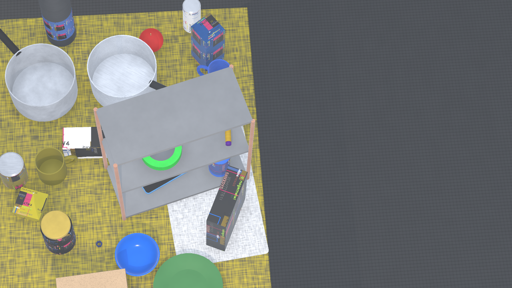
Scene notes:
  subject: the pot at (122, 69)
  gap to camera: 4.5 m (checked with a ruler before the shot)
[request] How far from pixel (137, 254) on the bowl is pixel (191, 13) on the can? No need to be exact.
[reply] 0.9 m
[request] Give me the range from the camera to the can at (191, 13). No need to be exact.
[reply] 4.4 m
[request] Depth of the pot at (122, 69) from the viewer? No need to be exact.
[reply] 4.5 m
